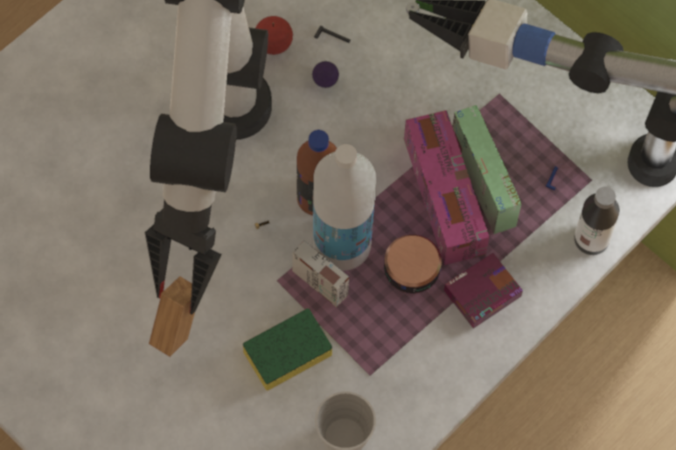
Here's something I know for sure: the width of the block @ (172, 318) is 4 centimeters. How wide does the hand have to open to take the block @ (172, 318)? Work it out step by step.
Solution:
True size = 4.0 cm, as given
Answer: 4.0 cm
